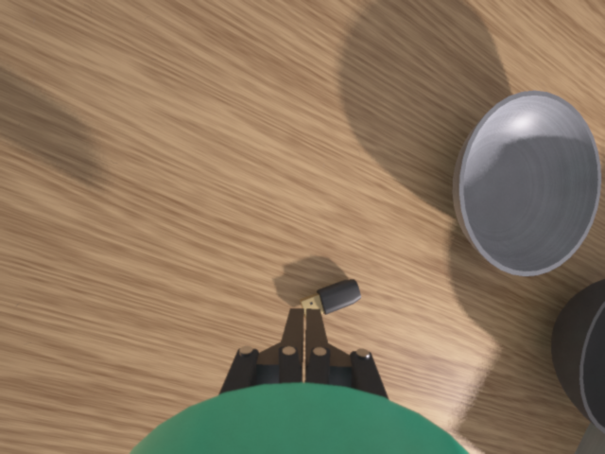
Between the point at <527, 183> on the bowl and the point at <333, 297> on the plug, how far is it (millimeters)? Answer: 173
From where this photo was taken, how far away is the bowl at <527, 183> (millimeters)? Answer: 222
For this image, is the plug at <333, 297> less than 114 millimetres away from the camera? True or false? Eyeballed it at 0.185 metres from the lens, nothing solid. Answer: false
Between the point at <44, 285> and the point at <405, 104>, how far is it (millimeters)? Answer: 232
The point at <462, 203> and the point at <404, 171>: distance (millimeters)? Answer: 43
